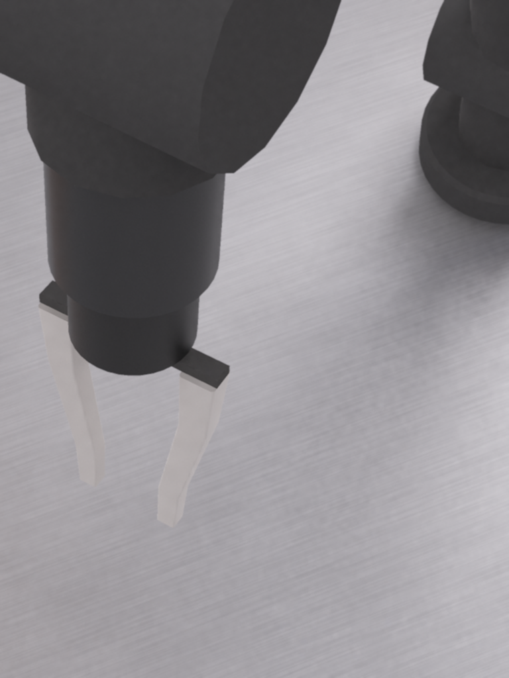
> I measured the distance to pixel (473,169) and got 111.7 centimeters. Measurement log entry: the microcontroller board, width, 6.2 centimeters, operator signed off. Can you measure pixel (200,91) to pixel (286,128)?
73.6 centimeters
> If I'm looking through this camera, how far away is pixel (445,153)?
112.4 centimeters
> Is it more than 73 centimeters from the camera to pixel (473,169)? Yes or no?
yes
